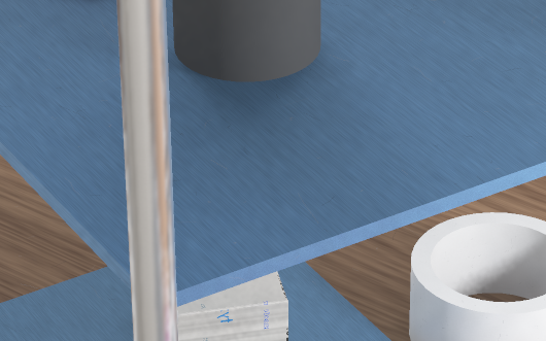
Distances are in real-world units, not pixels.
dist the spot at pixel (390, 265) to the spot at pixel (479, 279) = 58 millimetres.
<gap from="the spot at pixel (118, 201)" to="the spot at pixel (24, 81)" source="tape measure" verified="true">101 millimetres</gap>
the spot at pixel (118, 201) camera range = 878 millimetres.
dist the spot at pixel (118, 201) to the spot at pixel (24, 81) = 101 millimetres.
